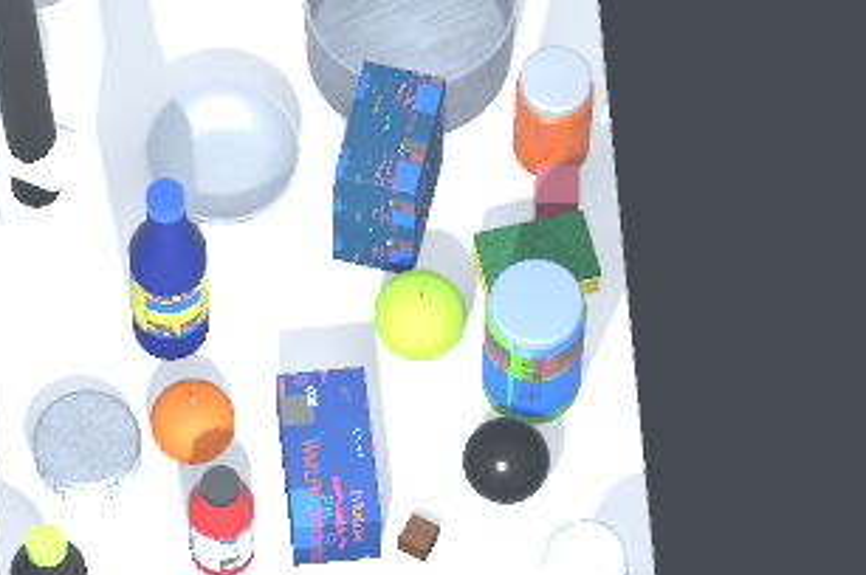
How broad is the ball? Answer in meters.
0.07 m
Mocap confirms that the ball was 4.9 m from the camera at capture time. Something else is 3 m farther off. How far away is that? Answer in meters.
7.9 m
